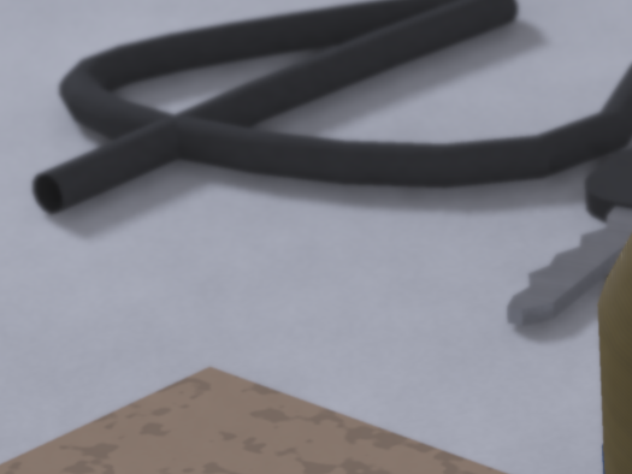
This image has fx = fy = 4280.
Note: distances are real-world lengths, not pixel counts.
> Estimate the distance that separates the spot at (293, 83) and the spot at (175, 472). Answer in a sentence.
A straight line from the spot at (293, 83) to the spot at (175, 472) would be 6.6 inches long.
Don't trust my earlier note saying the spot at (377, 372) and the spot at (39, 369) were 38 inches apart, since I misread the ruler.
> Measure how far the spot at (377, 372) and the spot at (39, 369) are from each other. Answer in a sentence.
The distance from the spot at (377, 372) to the spot at (39, 369) is 1.5 inches.
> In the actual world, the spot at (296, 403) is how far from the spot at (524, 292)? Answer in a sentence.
The distance from the spot at (296, 403) to the spot at (524, 292) is 3.8 inches.
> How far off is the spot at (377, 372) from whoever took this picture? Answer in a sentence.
The spot at (377, 372) is at a depth of 18 inches.
